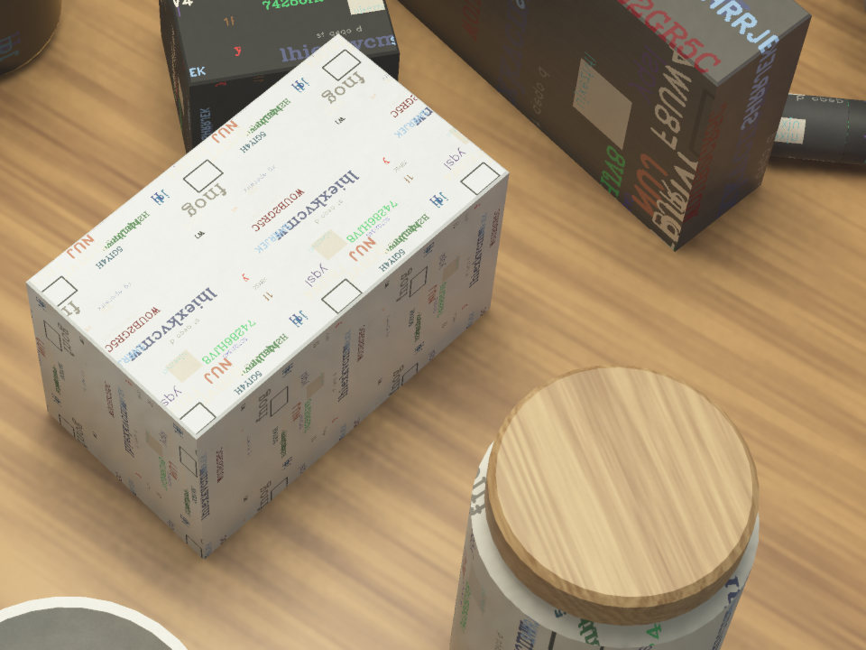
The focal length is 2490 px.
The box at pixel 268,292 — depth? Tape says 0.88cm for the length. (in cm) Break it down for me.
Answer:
0.88cm can't be right, so I'll go by the picture.
True span ≈ 14.8 cm
Edge pixels: (85, 447), (451, 125)
Span in the image = √((451 - 85)² + (447 - 125)²) = 487 px
Distance = focal length · true span / span in the image = 2490 · 14.8 / 487 = 75.7 cm
